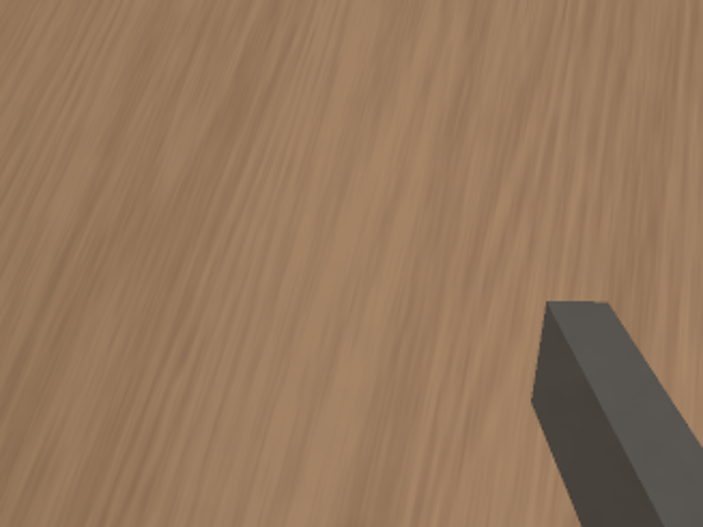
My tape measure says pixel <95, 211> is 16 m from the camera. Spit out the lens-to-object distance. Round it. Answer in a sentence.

It looks closer to 16 inches, so I'd double-check that 16 m.

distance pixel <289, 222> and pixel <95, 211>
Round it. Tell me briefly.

Straight line: 4 inches.

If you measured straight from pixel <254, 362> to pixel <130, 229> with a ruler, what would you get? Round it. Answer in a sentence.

I'd say 4 inches.

